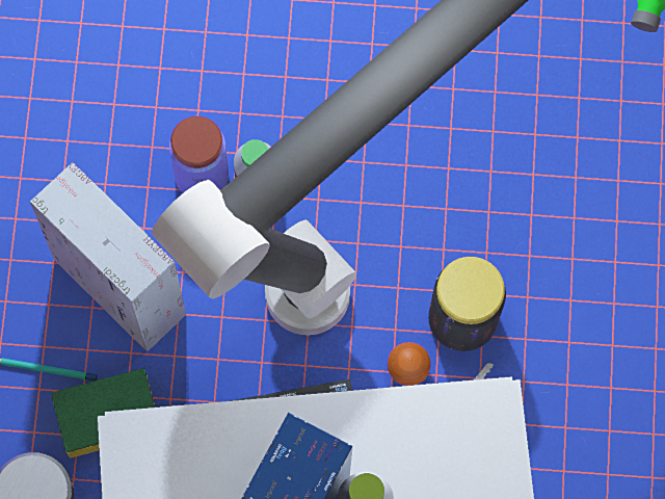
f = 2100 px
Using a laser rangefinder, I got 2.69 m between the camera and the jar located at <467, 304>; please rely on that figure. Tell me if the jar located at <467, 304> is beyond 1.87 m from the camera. yes
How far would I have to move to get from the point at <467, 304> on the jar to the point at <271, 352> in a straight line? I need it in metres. 0.3 m
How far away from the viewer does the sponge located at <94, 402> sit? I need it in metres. 2.76 m
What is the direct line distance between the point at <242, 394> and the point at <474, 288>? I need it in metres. 0.35 m
